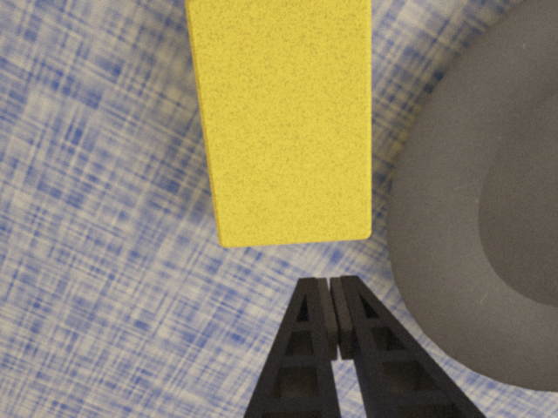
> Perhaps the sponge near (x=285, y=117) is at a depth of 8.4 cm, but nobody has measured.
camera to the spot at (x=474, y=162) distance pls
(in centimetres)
Depth: 24 centimetres.
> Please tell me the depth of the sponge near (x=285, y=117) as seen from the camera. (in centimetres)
That's 20.8 centimetres.
